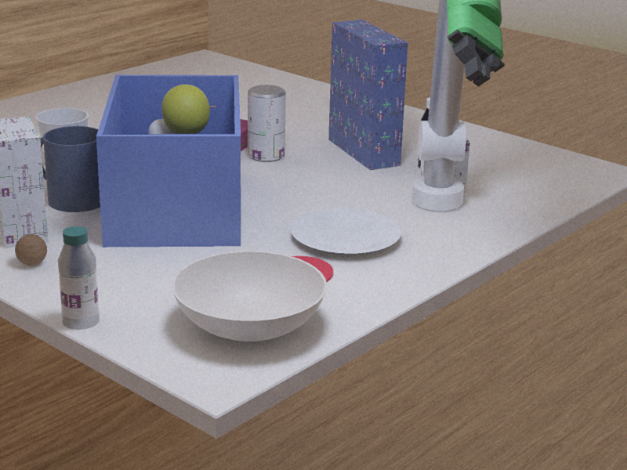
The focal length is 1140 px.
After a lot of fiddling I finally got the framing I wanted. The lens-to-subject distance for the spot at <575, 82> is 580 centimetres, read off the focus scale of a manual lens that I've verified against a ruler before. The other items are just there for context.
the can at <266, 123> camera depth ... 201 centimetres
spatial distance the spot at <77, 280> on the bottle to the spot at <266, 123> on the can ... 66 centimetres
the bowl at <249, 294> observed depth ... 155 centimetres
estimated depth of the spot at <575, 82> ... 580 centimetres
